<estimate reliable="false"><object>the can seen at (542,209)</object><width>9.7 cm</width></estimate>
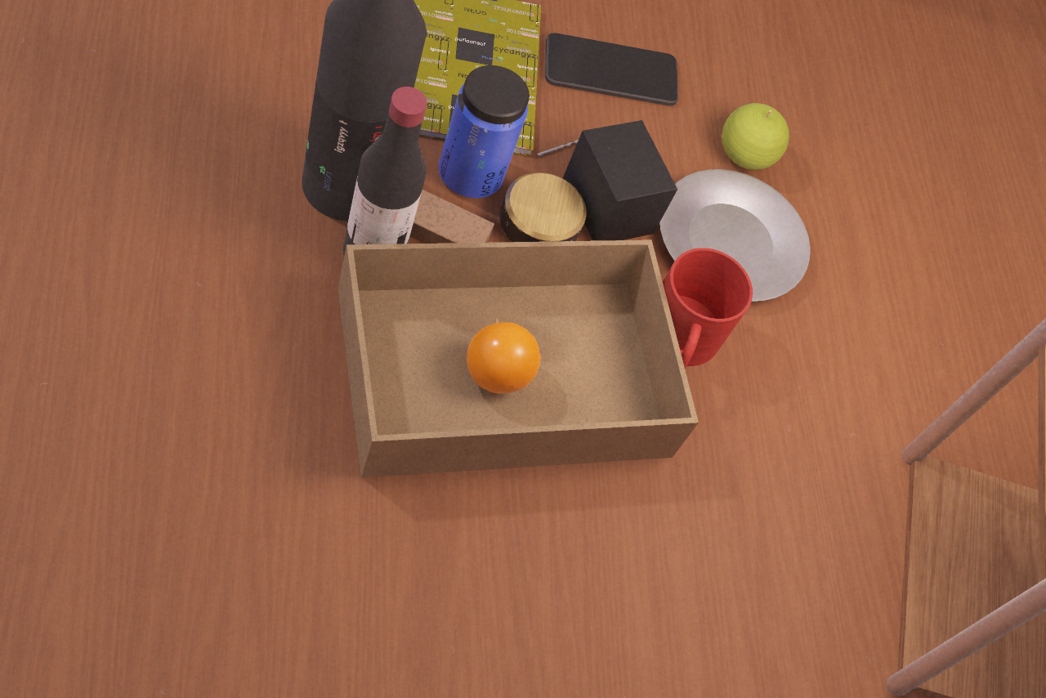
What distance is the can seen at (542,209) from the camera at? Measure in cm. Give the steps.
Physical size ≈ 8.7 cm
Edges: (501, 207), (585, 207)
Apparent size = 585 - 501 = 84 px
Focal length ≈ 1340 px
Depth = focal length · physical size / apparent size = 1340 · 8.7 / 84 = 138.8 cm
